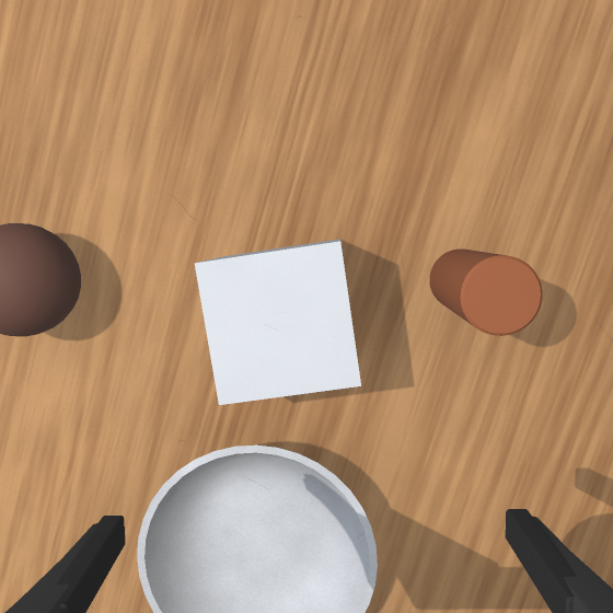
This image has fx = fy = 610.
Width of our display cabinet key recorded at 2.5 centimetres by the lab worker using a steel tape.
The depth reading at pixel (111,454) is 26 centimetres.
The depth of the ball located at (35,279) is 21.3 centimetres.
